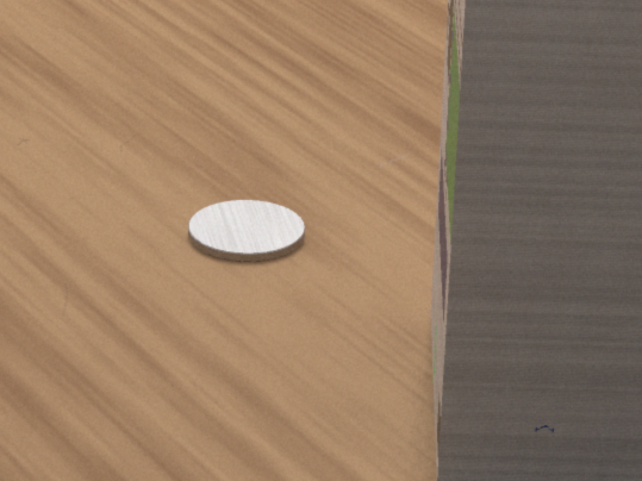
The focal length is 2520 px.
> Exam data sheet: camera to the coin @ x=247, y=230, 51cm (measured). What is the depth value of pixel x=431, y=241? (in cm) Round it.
51cm.
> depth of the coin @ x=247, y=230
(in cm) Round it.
51cm.
